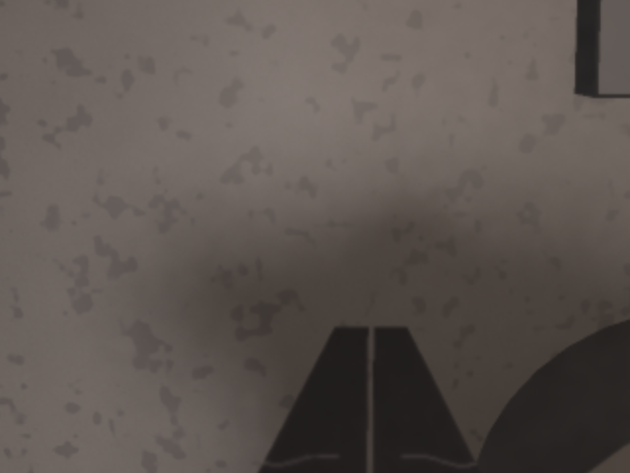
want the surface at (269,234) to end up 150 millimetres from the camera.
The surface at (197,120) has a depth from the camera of 179 millimetres.
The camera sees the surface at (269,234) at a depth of 182 millimetres.
